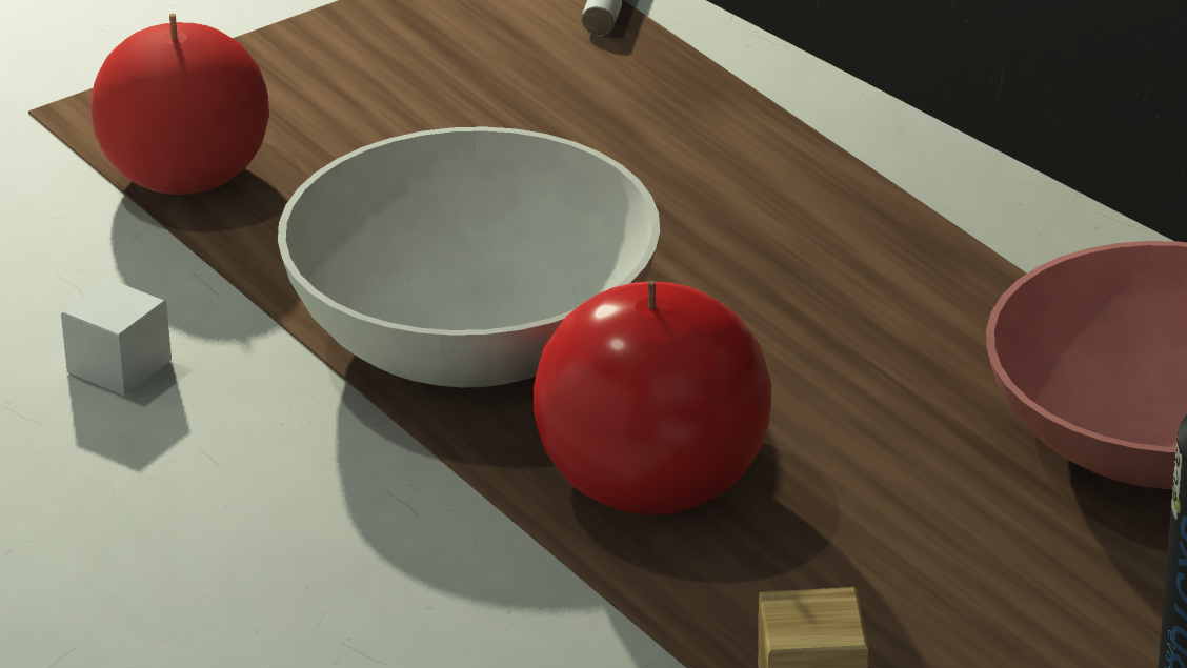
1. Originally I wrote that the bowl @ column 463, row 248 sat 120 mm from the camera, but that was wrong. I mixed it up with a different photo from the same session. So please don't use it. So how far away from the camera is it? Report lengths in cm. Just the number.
159
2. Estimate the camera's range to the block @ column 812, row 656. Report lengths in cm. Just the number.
135
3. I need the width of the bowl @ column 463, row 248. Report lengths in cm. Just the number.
14
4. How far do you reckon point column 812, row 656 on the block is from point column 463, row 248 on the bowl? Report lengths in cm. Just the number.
30
